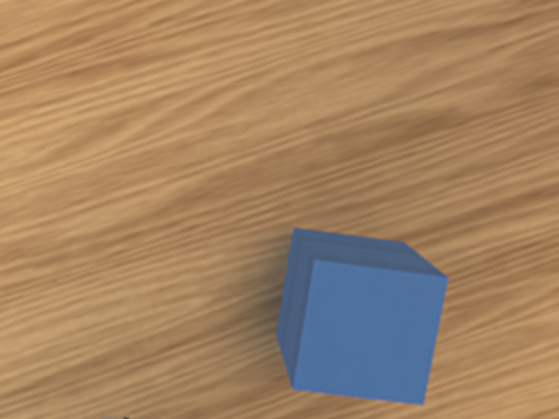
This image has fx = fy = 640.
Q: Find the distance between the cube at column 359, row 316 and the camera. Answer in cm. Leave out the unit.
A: 19.6
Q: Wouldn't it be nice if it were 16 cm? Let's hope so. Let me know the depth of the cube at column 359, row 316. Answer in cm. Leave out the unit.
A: 19.6
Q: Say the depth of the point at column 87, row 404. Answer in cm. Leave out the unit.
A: 23.3
